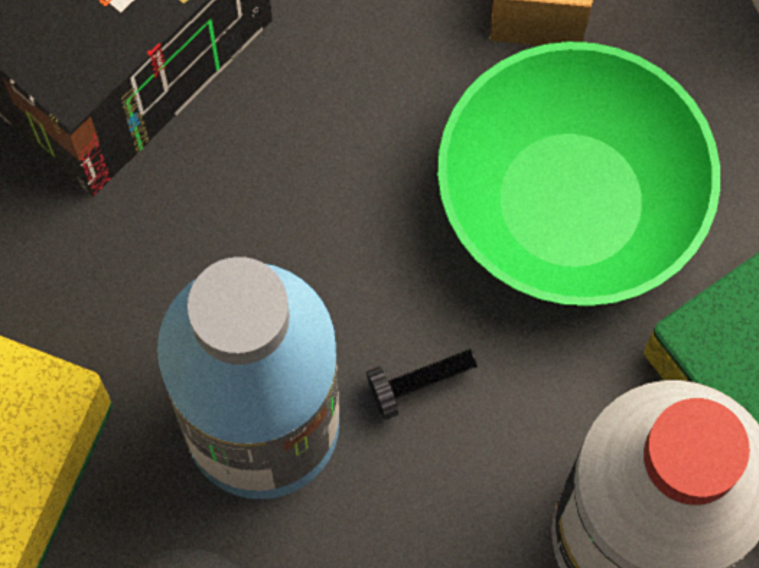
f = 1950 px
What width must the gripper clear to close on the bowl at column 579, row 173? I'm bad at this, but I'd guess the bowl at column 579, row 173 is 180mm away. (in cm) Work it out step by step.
Distance from the camera: about 72.1 cm
Opposite edges: (439, 173), (719, 173)
Size in the image = 719 - 439 = 280 px
Actual size = distance from the camera * size in the image / focal length = 72.1 * 280 / 1950 = 10.4 cm
